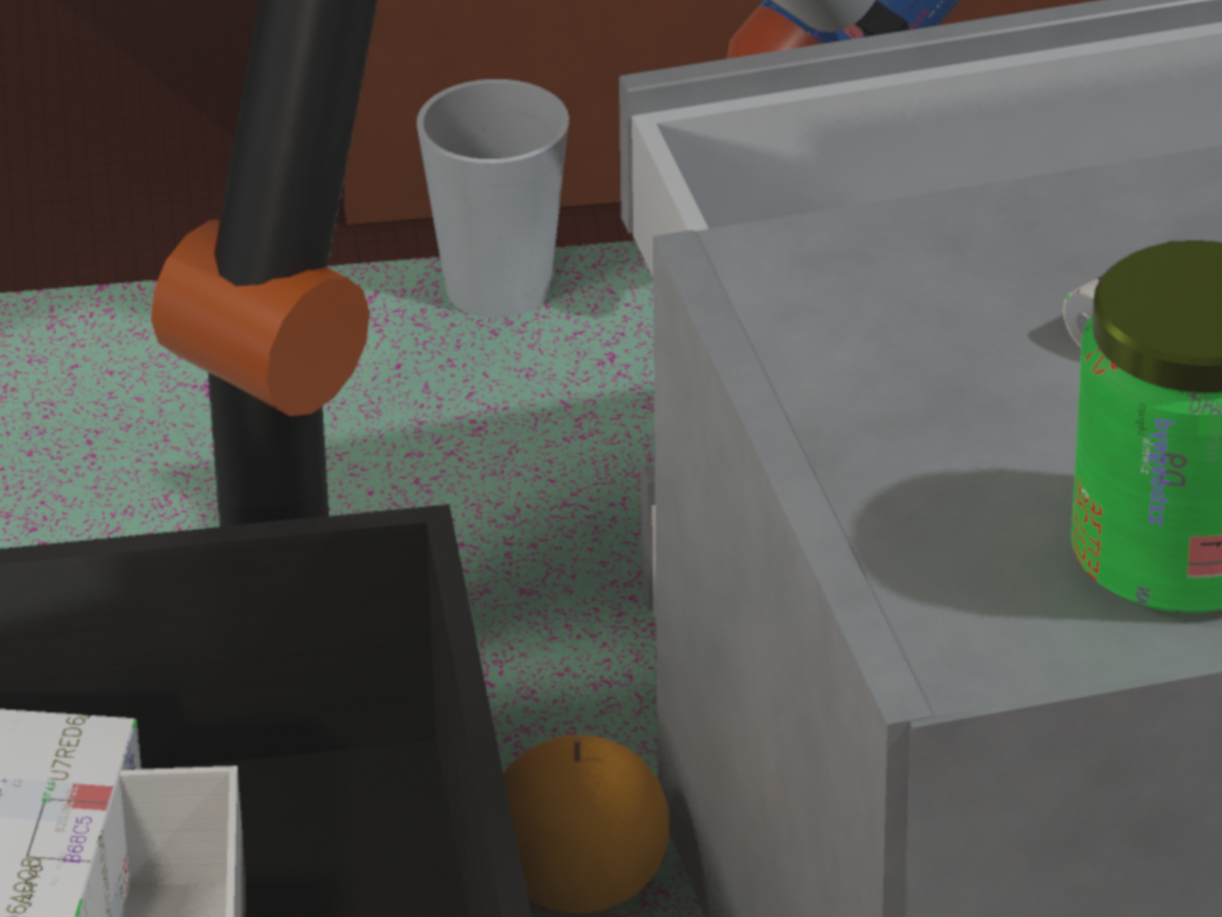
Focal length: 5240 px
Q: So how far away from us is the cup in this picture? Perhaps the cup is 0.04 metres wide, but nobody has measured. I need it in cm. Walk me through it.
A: Actual size ≈ 6.0 cm
Opposite edges: (430, 198), (558, 198)
Size in pixels = 558 - 430 = 128 px
Distance from the camera = focal length * actual size / size in pixels = 5240 * 6.0 / 128 = 245.6 cm
